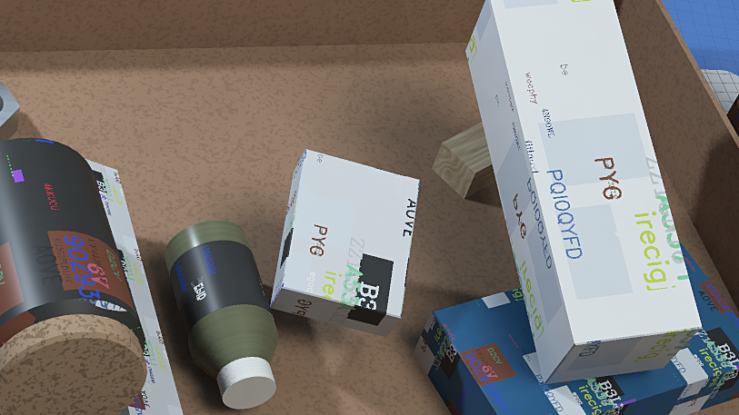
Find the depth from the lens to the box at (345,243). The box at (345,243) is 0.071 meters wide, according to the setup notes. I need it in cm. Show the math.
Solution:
Real size = 7.1 cm (from the question)
Opposite edges: (283, 232), (409, 254)
Apparent size = sqrt((409 - 283)^2 + (254 - 232)^2) = 128 px
Focal length: about 1640 px
Distance from the camera = focal length * real size / apparent size = 1640 * 7.1 / 128 = 91.0 cm
